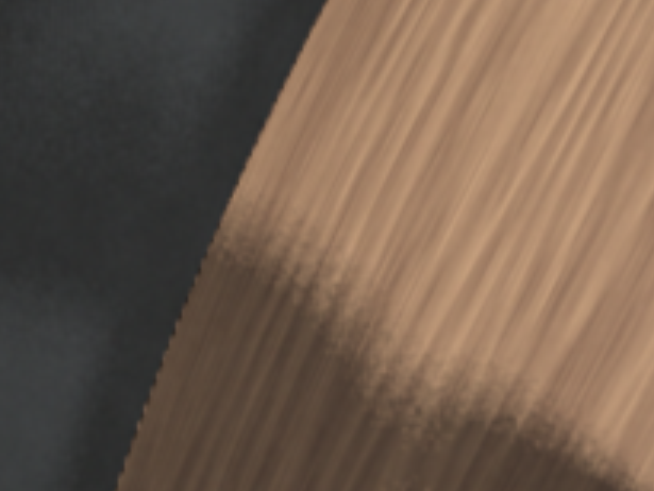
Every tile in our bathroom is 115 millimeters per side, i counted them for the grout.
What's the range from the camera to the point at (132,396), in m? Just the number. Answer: 0.634
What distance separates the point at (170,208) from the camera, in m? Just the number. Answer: 0.574
